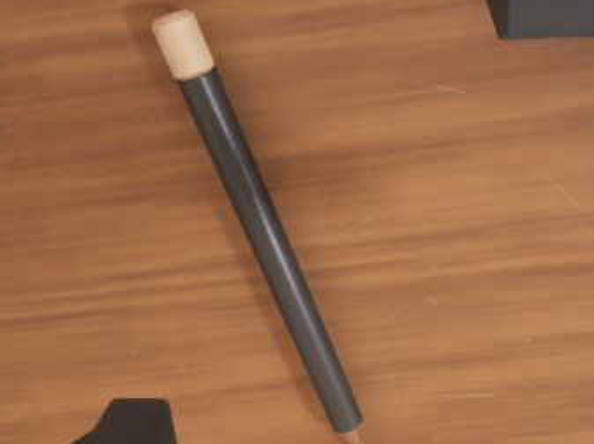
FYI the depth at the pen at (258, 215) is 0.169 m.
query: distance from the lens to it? Depth: 0.169 m.
